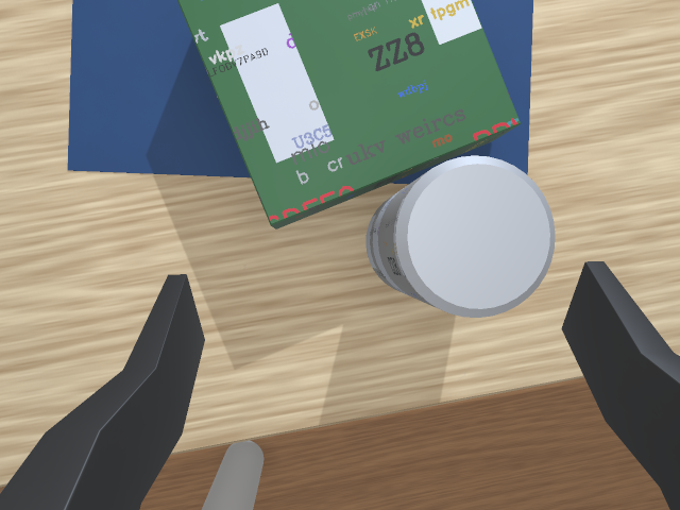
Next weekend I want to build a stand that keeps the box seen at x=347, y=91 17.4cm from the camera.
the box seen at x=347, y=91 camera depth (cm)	27.9
